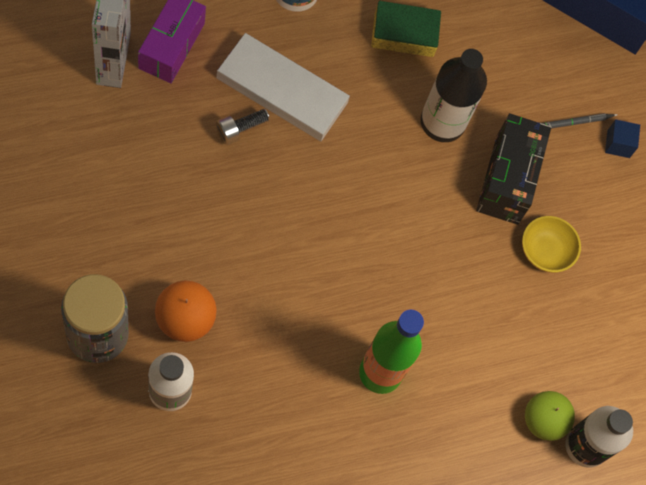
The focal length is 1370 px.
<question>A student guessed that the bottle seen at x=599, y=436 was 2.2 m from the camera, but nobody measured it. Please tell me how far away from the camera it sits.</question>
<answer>1.74 m</answer>
